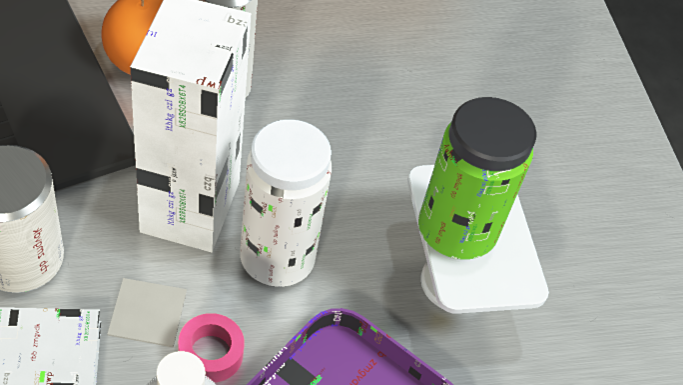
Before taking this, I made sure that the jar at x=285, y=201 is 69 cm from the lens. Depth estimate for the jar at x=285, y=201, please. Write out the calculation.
Depth ~ 69.0 cm, as given
No estimate is needed, so the answer is 69.0 cm.
